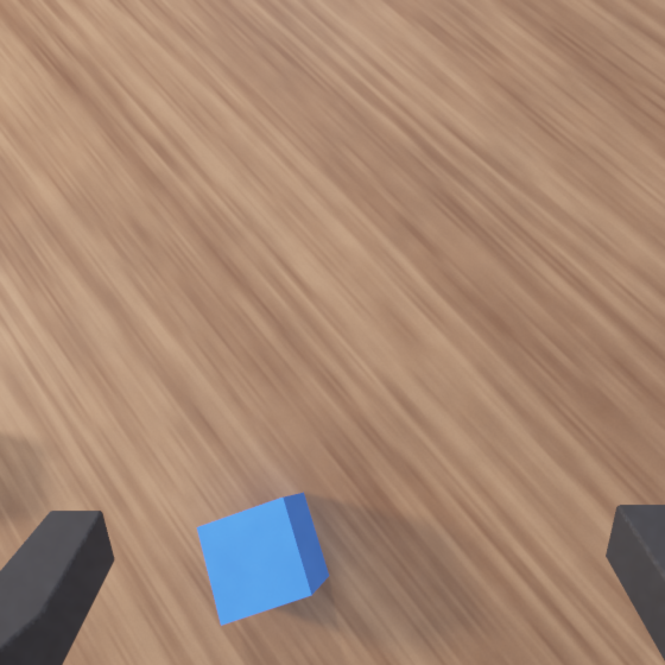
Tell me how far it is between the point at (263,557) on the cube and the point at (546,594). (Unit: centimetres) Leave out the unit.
10.6
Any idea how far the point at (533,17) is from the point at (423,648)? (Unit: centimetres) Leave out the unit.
28
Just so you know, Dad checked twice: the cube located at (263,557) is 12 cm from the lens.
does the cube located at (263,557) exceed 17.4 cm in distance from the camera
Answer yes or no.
no
